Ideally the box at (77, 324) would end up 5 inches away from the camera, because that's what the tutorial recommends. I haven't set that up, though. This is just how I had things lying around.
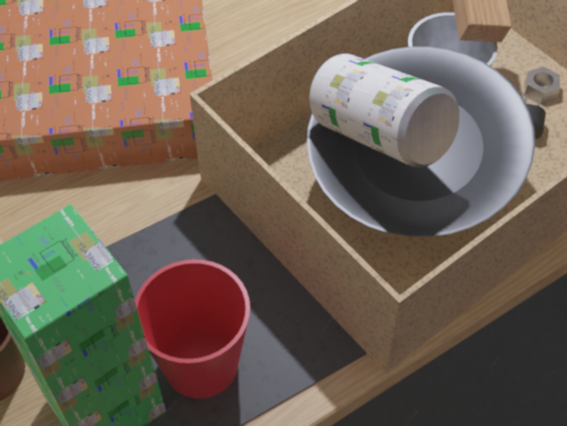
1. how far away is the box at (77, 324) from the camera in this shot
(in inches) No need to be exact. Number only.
22
